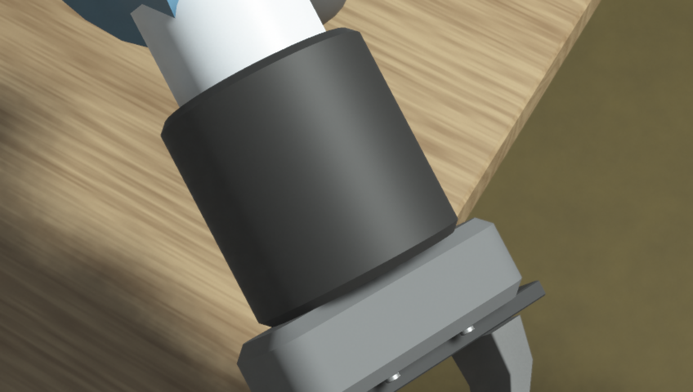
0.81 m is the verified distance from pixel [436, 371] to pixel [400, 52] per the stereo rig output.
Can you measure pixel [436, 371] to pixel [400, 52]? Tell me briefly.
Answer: The answer is 0.81 m.
